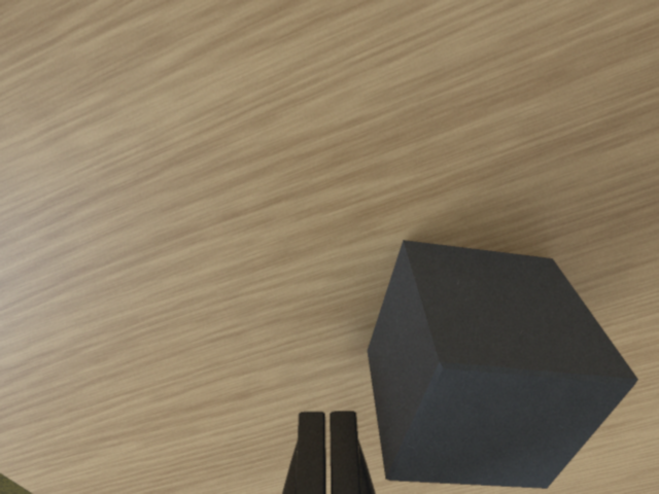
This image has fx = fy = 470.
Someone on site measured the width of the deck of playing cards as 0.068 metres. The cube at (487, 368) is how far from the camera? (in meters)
The range from the camera to the cube at (487, 368) is 0.09 metres.
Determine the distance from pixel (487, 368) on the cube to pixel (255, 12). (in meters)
From pixel (487, 368) on the cube to pixel (255, 12) it is 0.08 metres.
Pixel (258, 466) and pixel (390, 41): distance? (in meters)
The direct distance between pixel (258, 466) and pixel (390, 41) works out to 0.15 metres.
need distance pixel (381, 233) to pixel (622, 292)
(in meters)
A string stretched from pixel (381, 233) to pixel (622, 292) would measure 0.07 metres.
